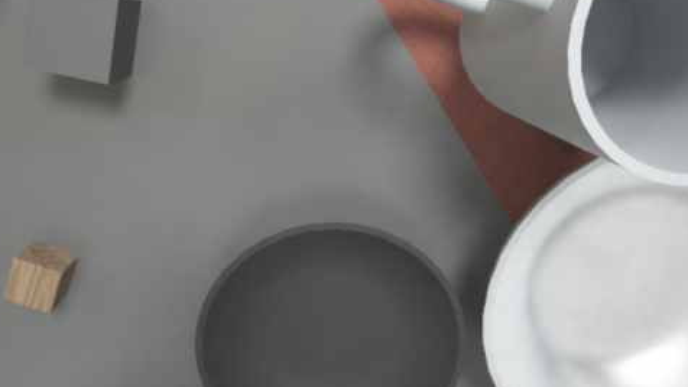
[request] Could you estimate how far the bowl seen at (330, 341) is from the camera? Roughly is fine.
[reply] 27 cm
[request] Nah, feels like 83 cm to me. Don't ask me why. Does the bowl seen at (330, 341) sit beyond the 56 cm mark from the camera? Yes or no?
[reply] no
